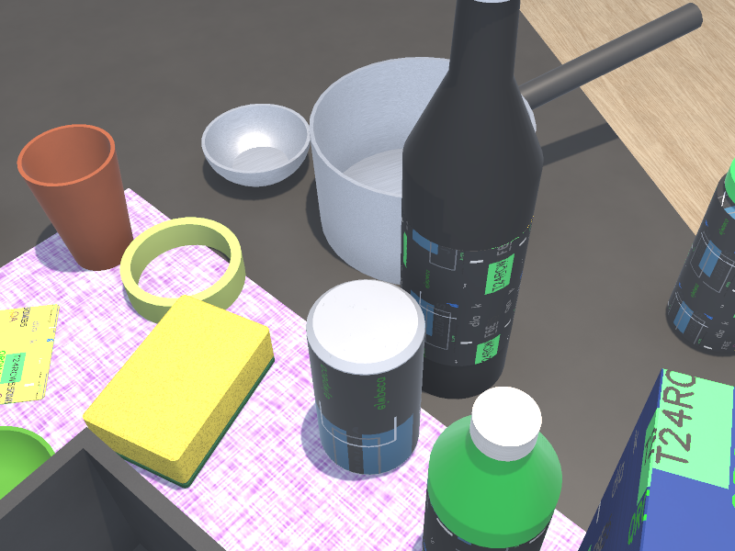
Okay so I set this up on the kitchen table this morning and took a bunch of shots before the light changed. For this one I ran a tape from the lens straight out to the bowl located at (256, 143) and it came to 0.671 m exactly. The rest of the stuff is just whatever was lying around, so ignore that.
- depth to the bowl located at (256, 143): 0.671 m
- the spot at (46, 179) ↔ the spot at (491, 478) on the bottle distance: 0.391 m
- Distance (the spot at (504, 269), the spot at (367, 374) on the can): 0.096 m
